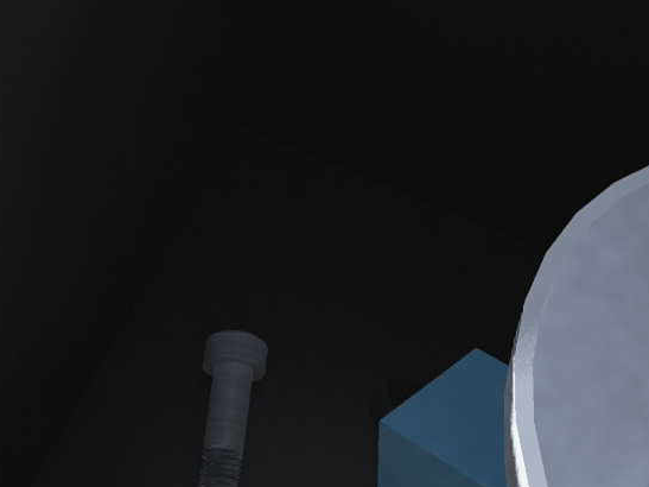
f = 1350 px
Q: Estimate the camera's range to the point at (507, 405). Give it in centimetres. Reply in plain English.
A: It's 21.7 centimetres away.
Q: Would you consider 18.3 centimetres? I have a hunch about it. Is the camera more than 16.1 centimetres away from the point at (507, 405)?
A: yep
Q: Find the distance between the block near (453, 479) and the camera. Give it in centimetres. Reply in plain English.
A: Roughly 25.4 centimetres from the viewpoint.
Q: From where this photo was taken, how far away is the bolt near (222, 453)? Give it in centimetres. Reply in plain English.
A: The camera is 38 centimetres from the bolt near (222, 453).
